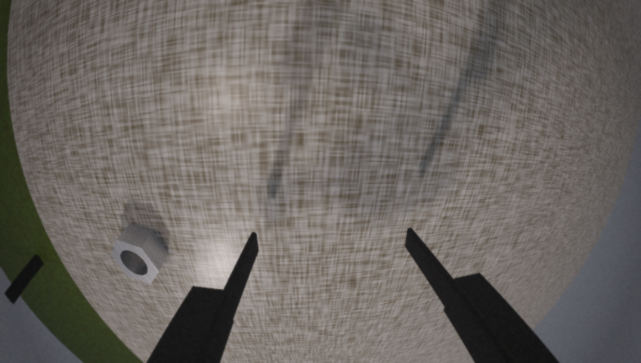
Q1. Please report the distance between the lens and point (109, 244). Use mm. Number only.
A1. 146

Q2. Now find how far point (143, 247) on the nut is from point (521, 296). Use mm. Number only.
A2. 523

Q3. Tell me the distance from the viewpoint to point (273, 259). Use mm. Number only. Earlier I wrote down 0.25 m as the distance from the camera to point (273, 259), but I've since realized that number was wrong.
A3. 167

